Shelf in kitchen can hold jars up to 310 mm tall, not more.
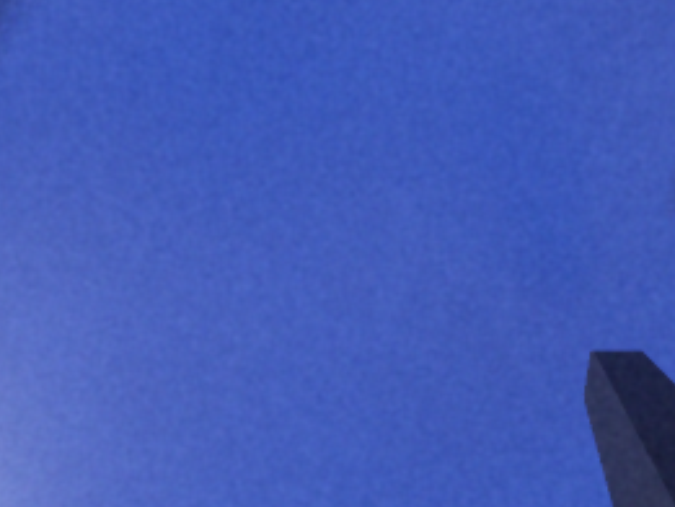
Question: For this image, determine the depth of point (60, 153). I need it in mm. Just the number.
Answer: 123

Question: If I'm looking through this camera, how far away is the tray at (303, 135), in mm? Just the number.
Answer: 123

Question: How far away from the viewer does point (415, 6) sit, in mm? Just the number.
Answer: 116

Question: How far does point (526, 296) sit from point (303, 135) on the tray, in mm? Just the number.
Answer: 34

